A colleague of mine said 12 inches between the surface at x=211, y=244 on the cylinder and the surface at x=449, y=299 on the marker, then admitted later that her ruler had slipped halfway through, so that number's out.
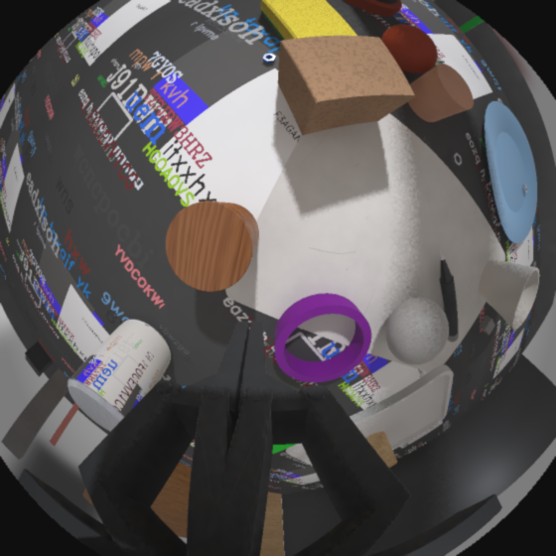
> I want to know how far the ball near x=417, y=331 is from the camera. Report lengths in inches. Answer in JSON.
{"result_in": 5.5}
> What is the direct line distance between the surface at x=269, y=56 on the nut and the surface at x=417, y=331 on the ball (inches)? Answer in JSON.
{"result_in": 10.7}
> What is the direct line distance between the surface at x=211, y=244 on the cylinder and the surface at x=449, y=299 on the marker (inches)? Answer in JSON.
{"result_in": 9.6}
